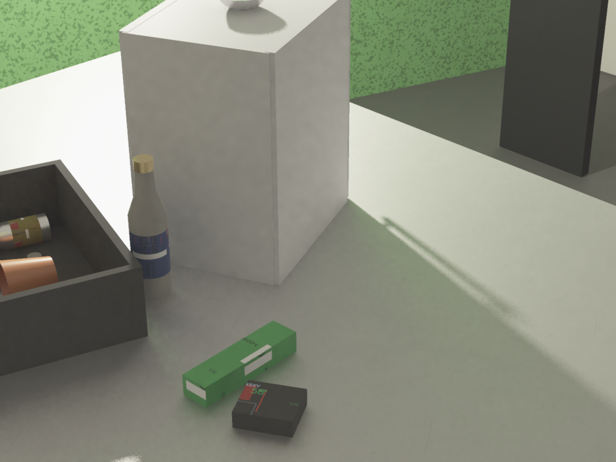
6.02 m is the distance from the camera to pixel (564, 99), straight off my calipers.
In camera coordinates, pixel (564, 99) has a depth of 6.02 m.
